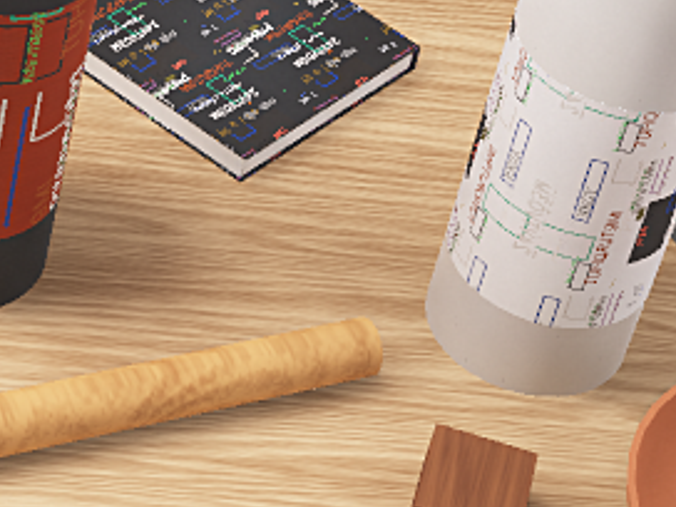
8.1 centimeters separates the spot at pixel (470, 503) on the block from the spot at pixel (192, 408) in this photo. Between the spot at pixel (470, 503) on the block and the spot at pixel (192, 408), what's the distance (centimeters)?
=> 8.1 centimeters.
